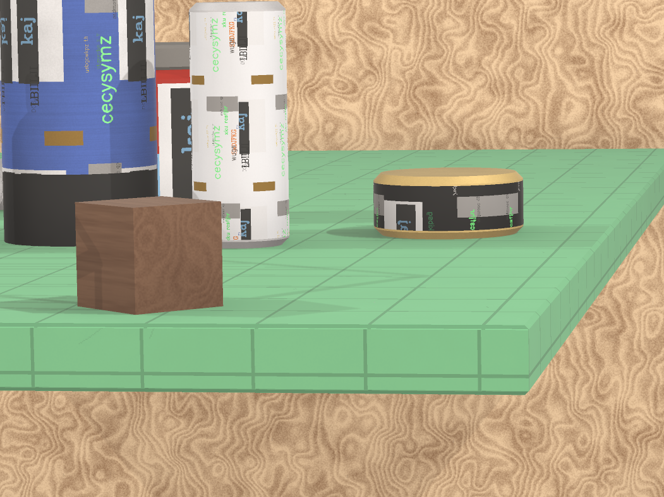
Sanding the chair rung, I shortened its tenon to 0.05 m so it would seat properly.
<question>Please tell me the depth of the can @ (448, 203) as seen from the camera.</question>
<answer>1.66 m.</answer>
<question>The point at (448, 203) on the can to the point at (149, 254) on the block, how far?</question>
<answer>0.37 m.</answer>
